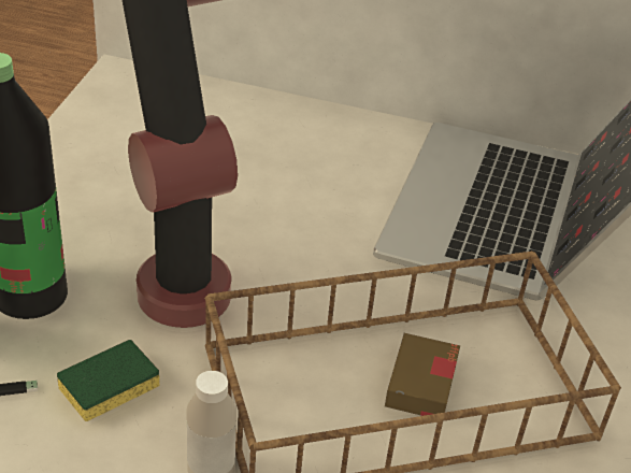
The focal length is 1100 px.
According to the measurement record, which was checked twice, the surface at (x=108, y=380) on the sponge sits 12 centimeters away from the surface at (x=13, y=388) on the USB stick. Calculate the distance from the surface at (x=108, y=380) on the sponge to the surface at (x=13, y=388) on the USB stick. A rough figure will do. 12 centimeters.
